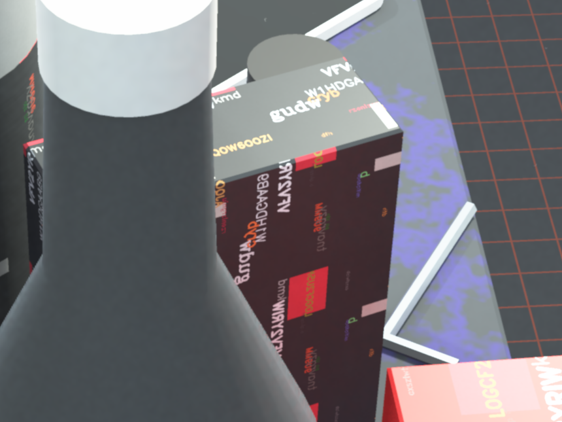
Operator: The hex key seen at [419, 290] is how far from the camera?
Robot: ~0.734 m
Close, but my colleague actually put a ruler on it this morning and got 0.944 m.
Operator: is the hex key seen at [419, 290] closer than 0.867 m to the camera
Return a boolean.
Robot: false
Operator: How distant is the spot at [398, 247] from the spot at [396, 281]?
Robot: ~0.022 m
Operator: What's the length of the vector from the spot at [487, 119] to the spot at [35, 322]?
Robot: ~2.088 m
